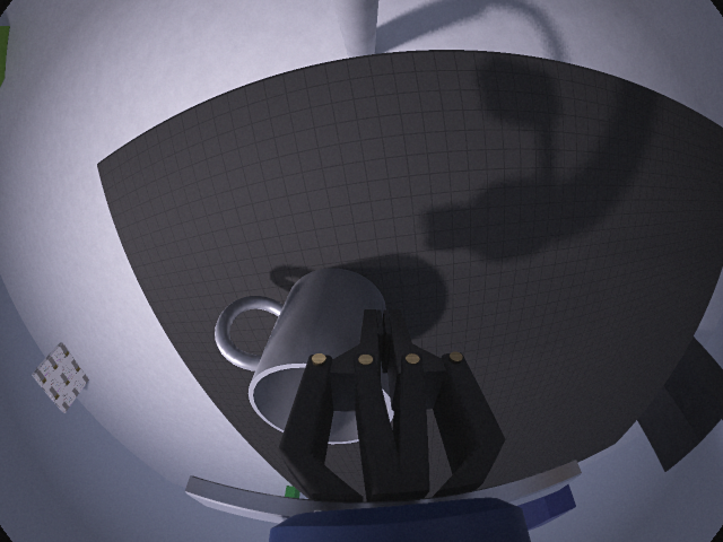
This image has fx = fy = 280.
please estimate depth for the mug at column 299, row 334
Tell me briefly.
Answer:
14 cm.
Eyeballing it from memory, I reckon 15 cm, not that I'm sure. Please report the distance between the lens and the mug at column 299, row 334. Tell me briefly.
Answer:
Maybe 14 cm.
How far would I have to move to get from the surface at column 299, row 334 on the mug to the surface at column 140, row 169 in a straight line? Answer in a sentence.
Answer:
I'd say 20 cm.
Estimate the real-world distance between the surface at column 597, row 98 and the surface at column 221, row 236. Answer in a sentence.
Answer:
It comes to 32 cm.
